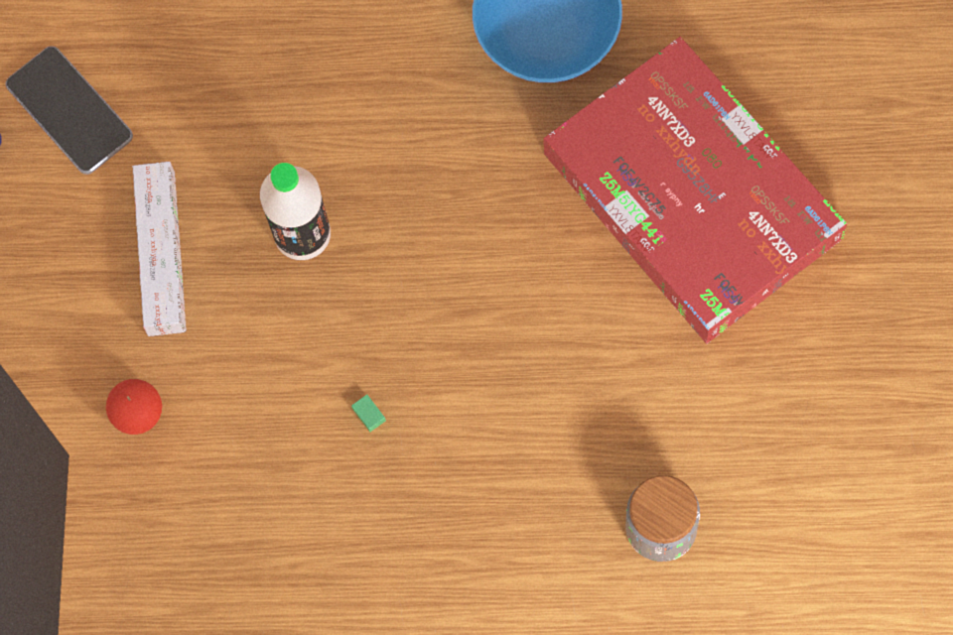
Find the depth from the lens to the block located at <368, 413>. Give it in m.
2.91
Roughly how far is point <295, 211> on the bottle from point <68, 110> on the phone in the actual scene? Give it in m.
0.37
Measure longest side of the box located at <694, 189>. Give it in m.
0.3
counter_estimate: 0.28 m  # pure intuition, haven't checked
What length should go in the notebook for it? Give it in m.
0.3
